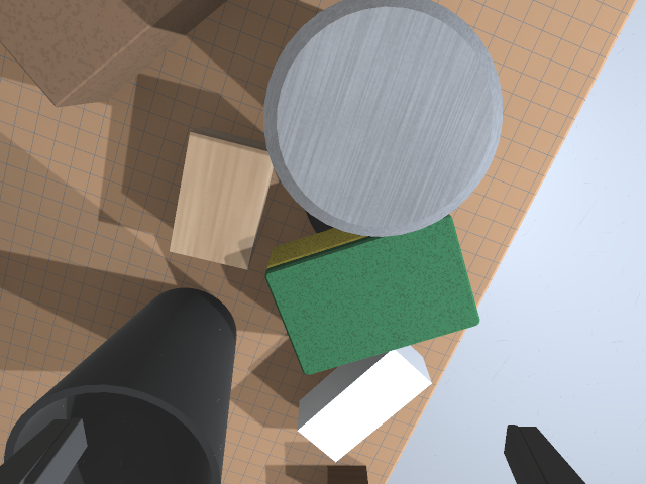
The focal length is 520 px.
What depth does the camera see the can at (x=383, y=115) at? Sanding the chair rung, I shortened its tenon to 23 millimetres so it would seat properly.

Roughly 139 millimetres from the viewpoint.

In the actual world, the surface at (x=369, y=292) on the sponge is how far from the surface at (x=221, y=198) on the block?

Close to 83 millimetres.

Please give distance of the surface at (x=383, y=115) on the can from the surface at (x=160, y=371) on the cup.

I get 126 millimetres.

